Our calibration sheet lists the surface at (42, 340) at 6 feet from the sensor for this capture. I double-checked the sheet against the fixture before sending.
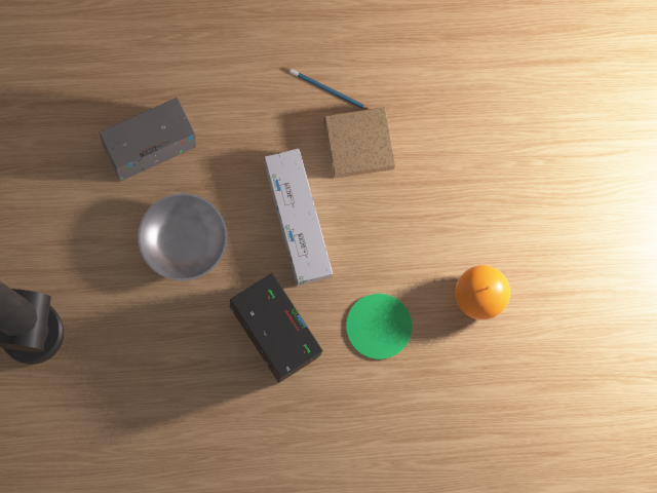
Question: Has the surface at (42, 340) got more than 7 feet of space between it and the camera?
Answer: no

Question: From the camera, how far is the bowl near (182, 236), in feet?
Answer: 6 feet

